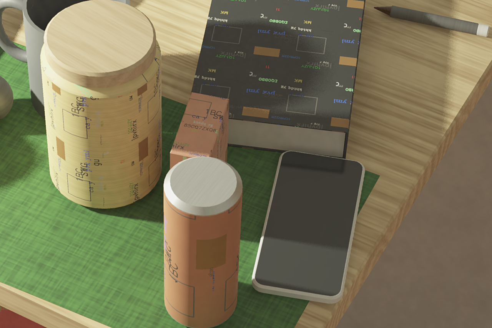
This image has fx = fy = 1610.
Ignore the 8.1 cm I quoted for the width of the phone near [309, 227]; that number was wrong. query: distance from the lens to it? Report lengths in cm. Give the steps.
Real size ≈ 6.8 cm
Endpoints: (265, 218), (353, 234)
Apparent size = sqrt((353 - 265)^2 + (234 - 218)^2) = 89 px
Depth = focal length * real size / apparent size = 1610 * 6.8 / 89 = 123.0 cm
